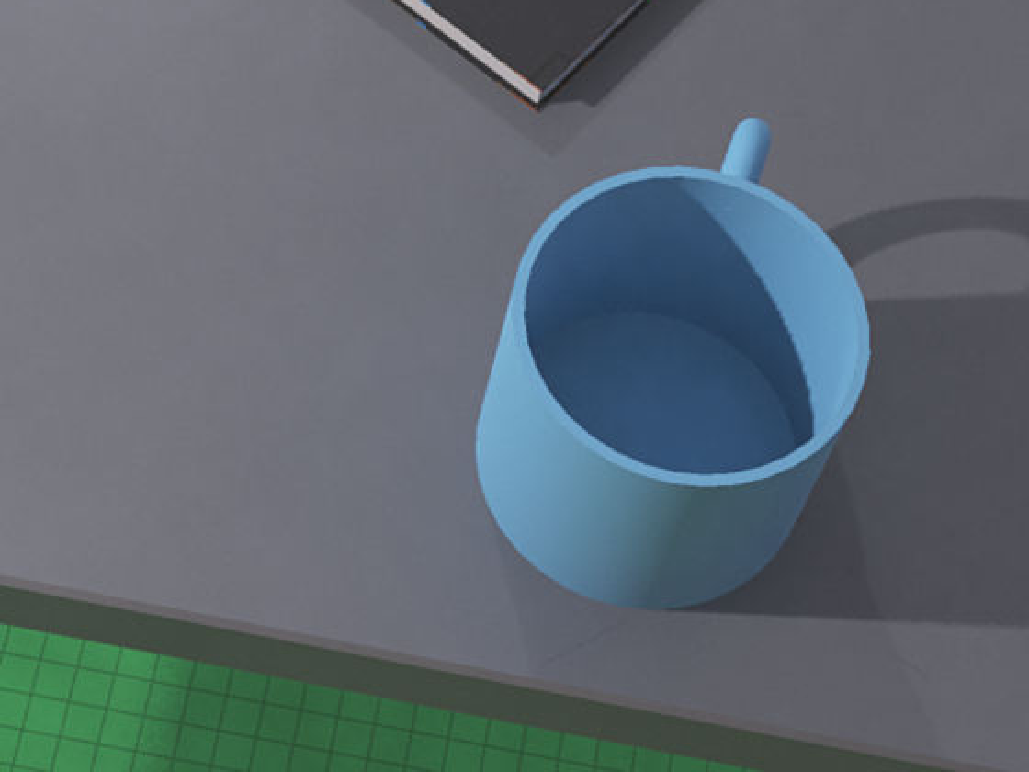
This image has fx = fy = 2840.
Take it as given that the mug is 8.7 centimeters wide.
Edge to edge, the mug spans 8.7 centimeters.
